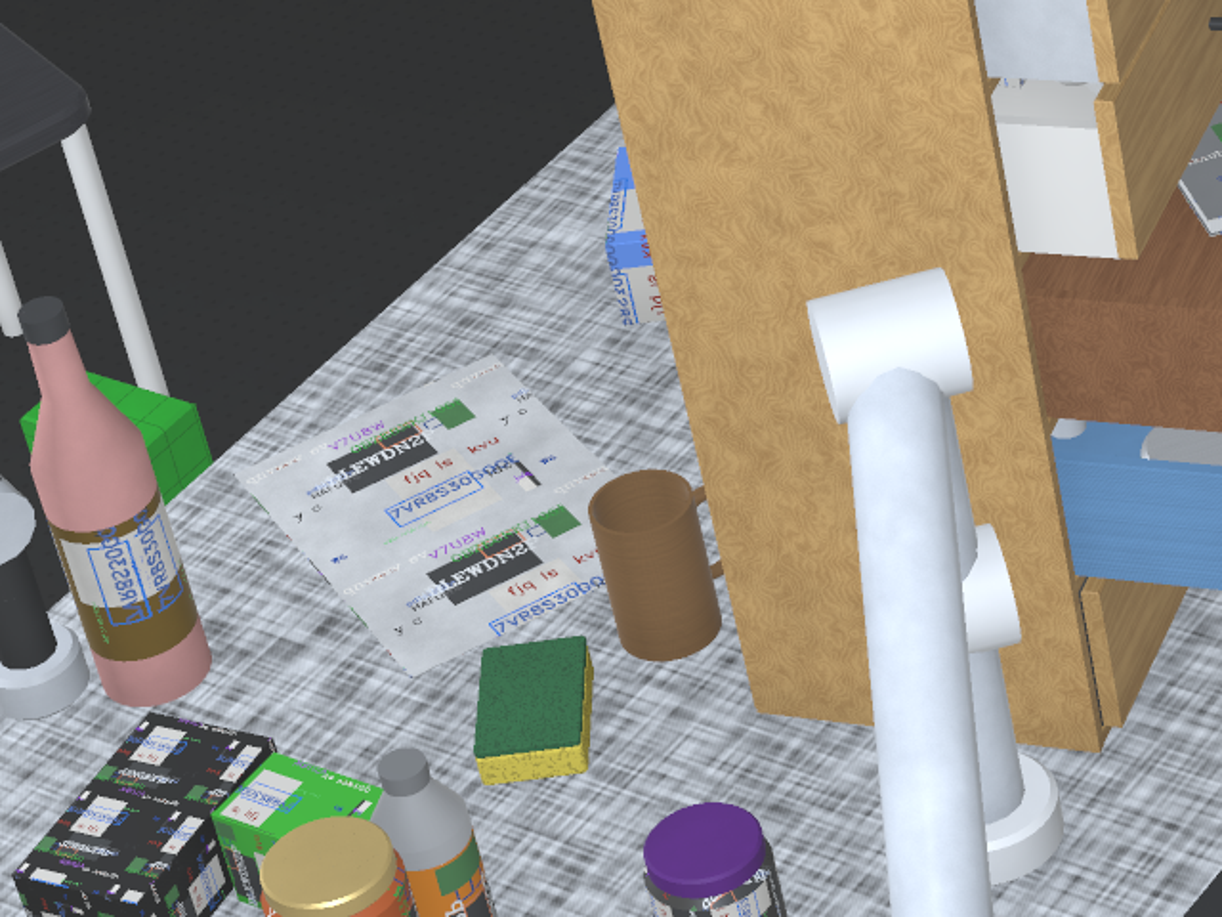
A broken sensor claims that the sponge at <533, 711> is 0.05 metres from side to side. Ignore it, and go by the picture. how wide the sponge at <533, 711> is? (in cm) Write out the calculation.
Distance from the camera ≈ 306.4 cm
Edge pixels: (478, 710), (590, 710)
Span in the image = 590 − 478 = 112 px
Focal length ≈ 4770 px
Physical span = distance from the camera × span in the image ÷ focal length = 306.4 × 112 ÷ 4770 = 7.2 cm
